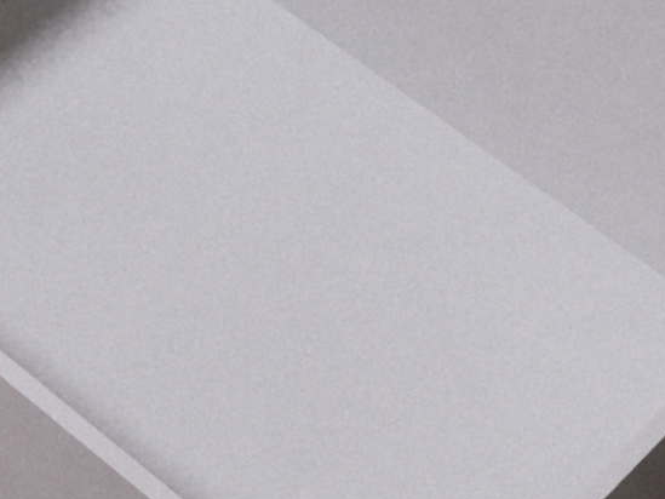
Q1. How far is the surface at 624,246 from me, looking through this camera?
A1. 20.9 in.

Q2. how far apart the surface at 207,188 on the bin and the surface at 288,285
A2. 1.1 in.

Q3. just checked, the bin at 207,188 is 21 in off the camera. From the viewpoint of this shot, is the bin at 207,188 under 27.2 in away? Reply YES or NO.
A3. YES.

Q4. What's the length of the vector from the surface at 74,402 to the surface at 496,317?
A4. 3.2 in.

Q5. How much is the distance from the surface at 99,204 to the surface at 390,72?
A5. 2.6 in.

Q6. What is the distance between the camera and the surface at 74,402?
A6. 19.8 in.

